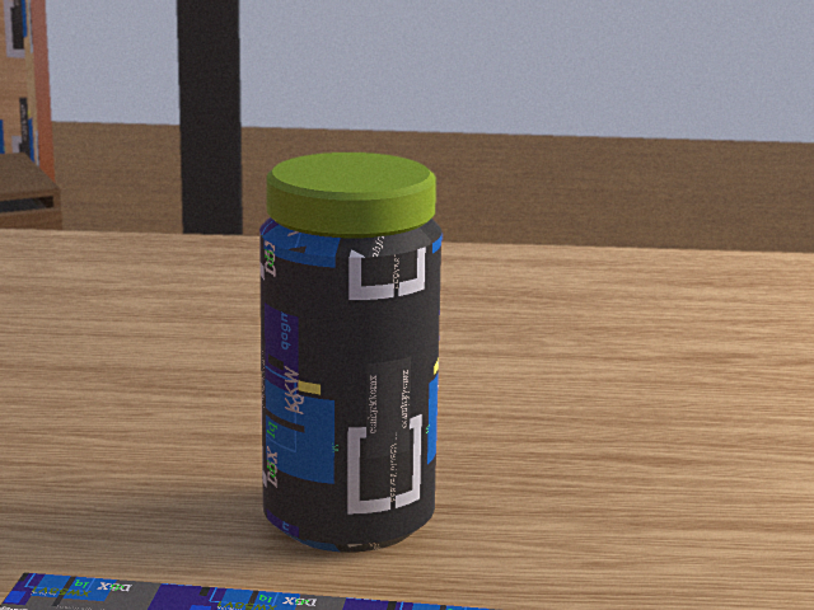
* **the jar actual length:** 134 mm
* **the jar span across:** 59 mm
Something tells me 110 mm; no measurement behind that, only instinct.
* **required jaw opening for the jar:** 59 mm
